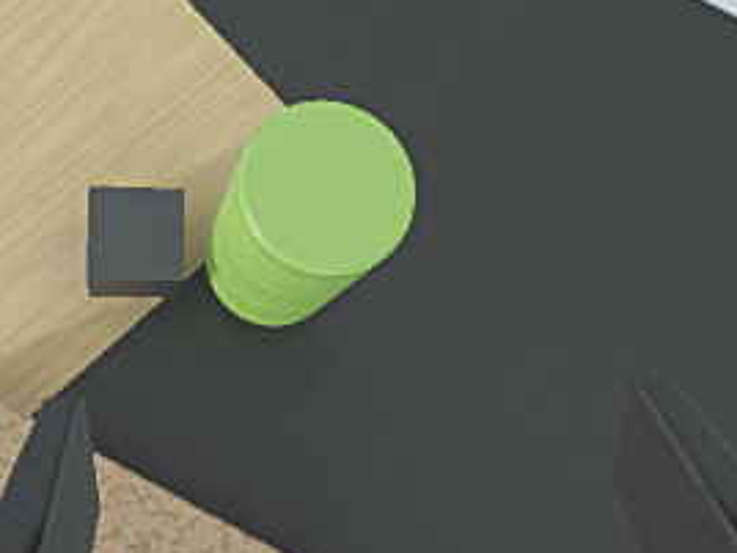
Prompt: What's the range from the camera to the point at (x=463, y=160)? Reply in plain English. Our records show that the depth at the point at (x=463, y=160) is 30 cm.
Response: The point at (x=463, y=160) has a depth from the camera of 30 cm.

